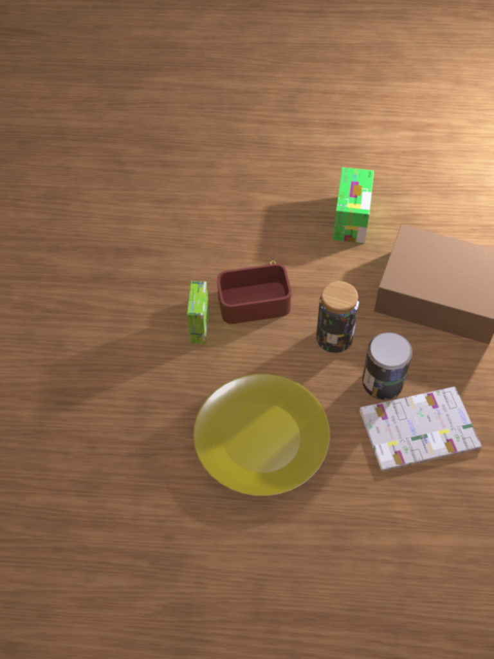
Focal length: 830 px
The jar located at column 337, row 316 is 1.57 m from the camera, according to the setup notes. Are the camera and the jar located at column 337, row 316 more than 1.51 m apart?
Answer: Yes.
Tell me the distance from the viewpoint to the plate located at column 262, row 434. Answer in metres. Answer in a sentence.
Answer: The scene depth at the plate located at column 262, row 434 is 1.57 m.
